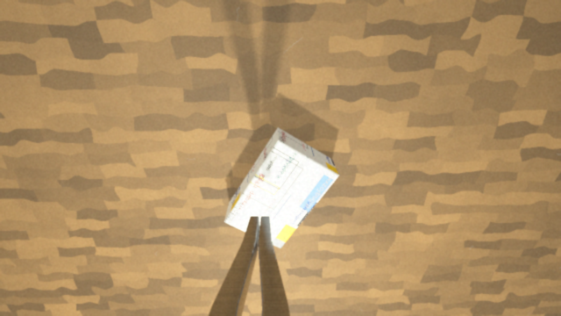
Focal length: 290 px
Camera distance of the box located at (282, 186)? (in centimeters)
Looks like 19.8 centimetres.
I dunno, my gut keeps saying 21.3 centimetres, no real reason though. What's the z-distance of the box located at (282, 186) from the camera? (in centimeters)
19.8 centimetres, roughly.
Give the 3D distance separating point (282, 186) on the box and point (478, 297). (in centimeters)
About 24.3 centimetres.
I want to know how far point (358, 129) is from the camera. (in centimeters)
Approximately 21 centimetres.
